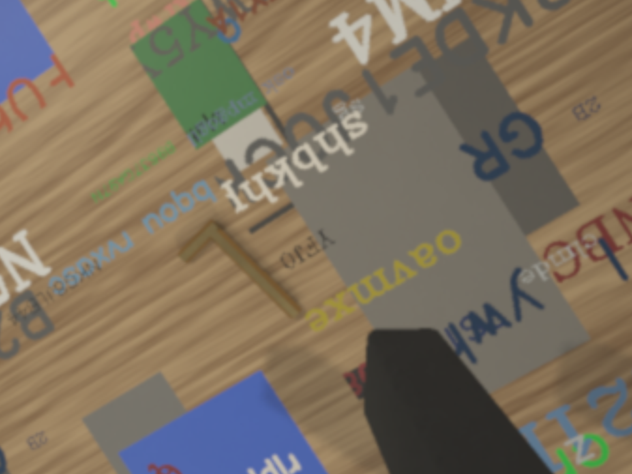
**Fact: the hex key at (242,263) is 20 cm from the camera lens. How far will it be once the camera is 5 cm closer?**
That would be 15 cm.

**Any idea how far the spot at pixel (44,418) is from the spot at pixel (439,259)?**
I get 13.5 cm.

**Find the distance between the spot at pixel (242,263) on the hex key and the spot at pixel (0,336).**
Straight line: 8.4 cm.

